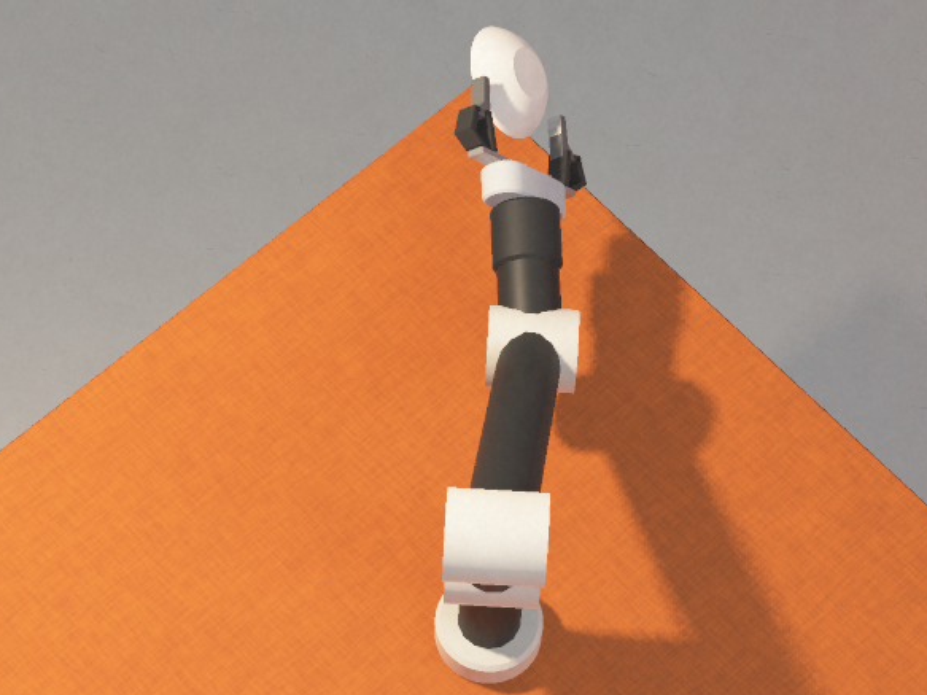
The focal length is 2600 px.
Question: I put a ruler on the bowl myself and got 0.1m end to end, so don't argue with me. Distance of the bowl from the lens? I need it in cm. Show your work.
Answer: Real size: about 10.0 cm (as stated)
Endpoints: (487, 27), (534, 129)
Size in pixels = sqrt((534 - 487)^2 + (129 - 27)^2) = 112 px
Depth = focal length * real size / size in pixels = 2600 * 10.0 / 112 = 232.1 cm
